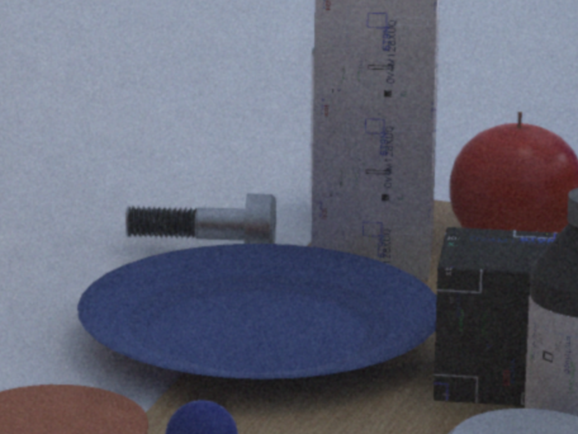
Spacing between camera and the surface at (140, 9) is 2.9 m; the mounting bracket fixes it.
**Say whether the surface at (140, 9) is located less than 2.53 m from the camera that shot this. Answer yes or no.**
no

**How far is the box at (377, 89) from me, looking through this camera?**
The depth is 2.1 m.

